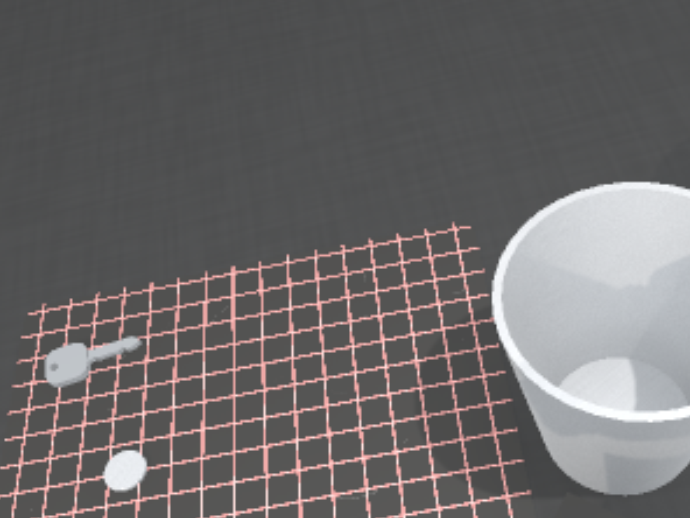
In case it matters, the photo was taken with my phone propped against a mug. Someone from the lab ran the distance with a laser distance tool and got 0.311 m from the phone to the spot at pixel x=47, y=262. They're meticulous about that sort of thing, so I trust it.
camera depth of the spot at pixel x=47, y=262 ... 0.311 m
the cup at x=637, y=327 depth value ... 0.216 m
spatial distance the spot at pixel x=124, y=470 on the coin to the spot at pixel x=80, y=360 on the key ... 0.046 m
